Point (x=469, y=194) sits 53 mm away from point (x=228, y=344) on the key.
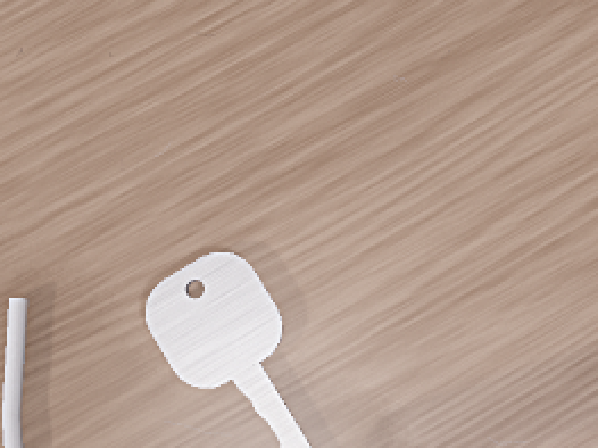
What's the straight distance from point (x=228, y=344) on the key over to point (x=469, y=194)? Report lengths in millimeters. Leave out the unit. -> 53
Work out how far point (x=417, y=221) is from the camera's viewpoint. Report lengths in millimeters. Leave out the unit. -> 137
